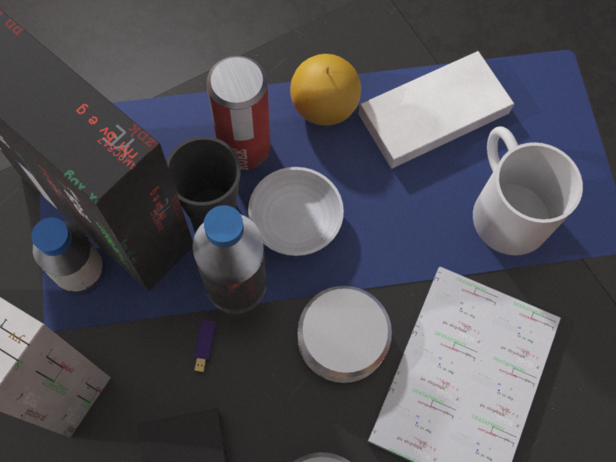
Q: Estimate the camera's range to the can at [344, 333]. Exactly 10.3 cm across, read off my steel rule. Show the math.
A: Real span ≈ 10.3 cm (your figure)
Endpoints: (302, 313), (385, 355)
Span in pixels = √((385 - 302)² + (355 - 313)²) = 93 px
Focal length ≈ 780 px
Depth = focal length · real span / span in pixels = 780 · 10.3 / 93 = 86.4 cm
